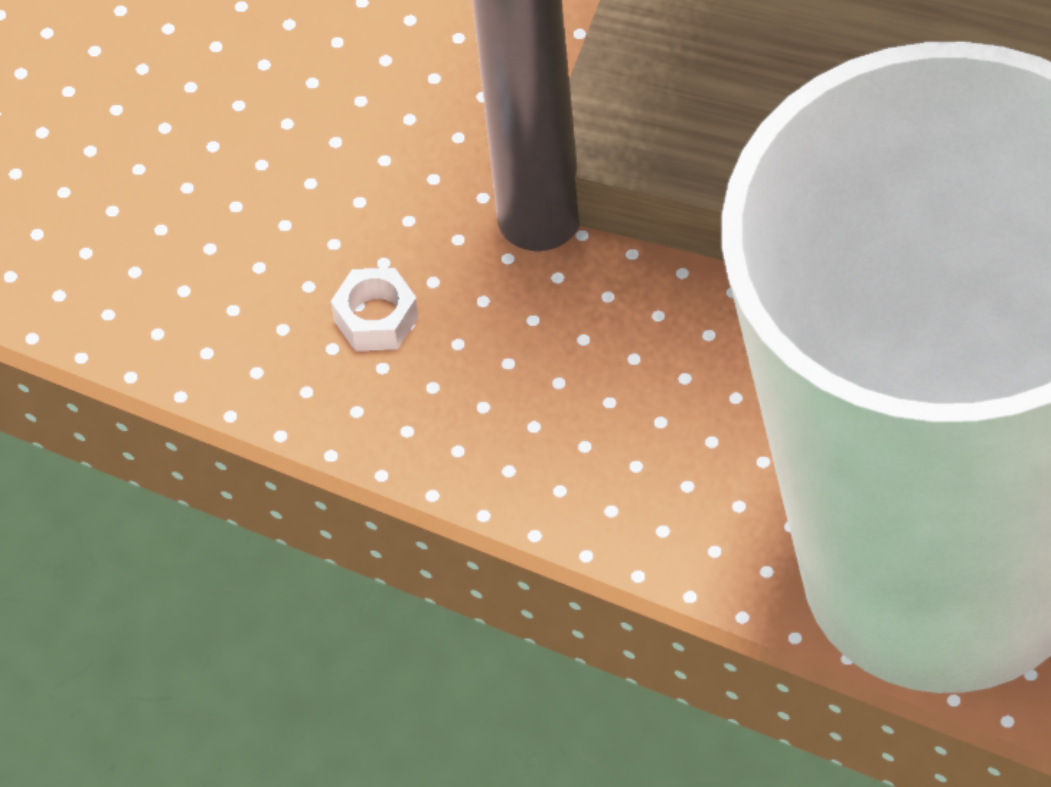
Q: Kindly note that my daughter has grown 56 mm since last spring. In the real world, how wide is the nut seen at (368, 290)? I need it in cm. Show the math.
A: Distance ≈ 98.8 cm
Opposite edges: (333, 311), (415, 307)
Size in pixels = √((415 − 333)² + (311 − 307)²) = 82 px
Focal length ≈ 5660 px
Actual size = distance × size in pixels ÷ focal length = 98.8 × 82 ÷ 5660 = 1.4 cm
